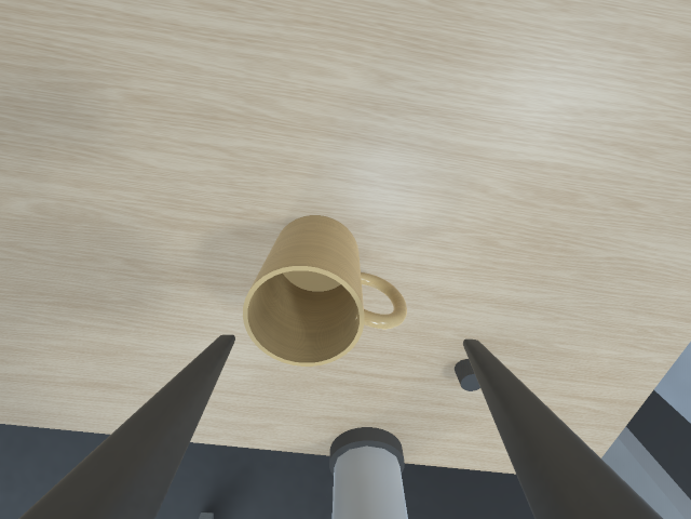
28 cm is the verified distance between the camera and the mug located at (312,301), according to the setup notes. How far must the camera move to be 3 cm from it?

25 cm

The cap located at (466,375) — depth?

31.6 cm

